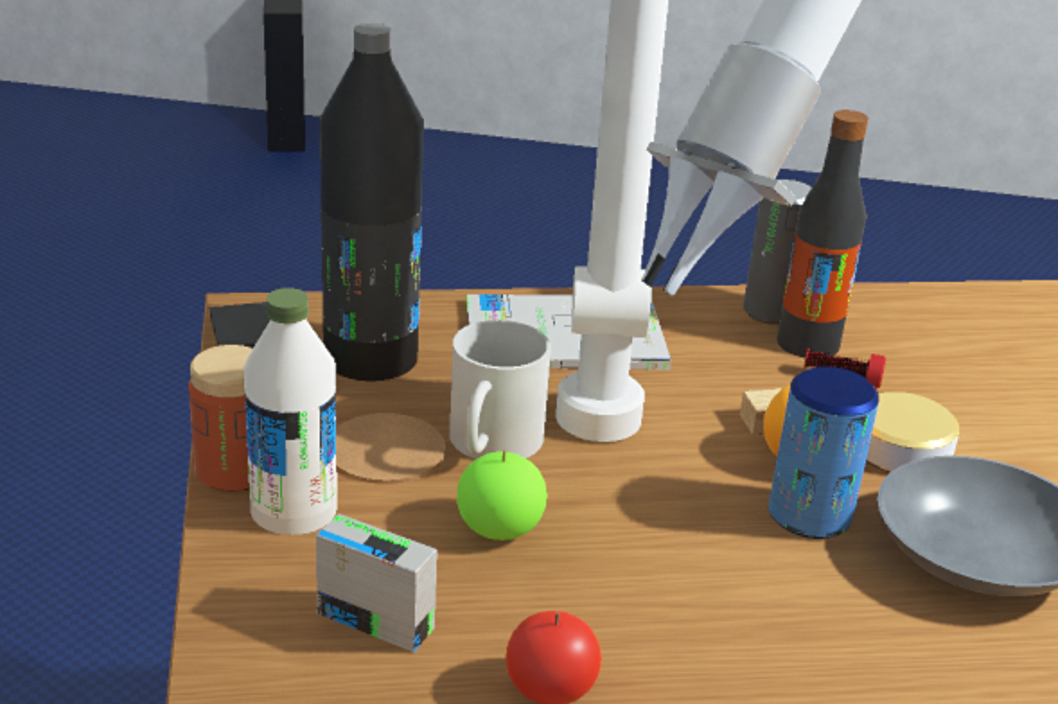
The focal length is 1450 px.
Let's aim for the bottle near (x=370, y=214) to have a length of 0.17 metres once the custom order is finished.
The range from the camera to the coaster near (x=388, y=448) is 1.21 metres.
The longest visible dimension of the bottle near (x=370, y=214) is 0.32 metres.
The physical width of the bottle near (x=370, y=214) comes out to 0.08 metres.
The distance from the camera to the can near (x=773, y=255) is 1.39 metres.
